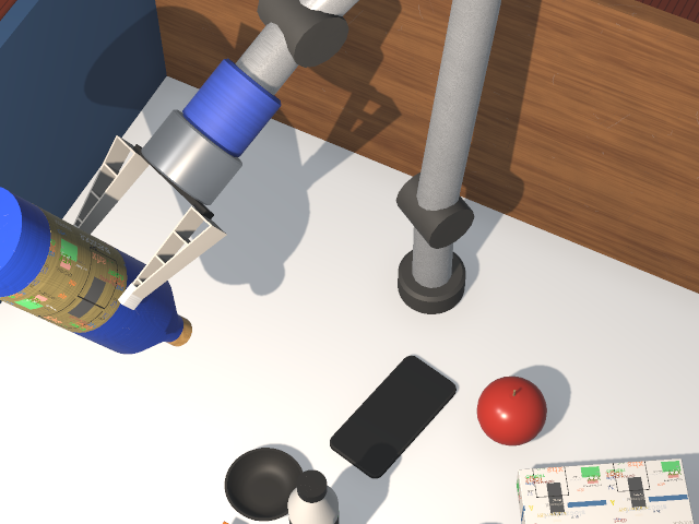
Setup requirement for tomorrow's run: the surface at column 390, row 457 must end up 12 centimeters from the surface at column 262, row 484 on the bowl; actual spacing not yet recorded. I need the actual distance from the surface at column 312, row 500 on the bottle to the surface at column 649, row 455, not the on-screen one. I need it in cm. 41
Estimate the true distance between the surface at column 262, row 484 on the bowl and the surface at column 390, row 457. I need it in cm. 14
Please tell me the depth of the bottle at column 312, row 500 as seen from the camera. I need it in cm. 174
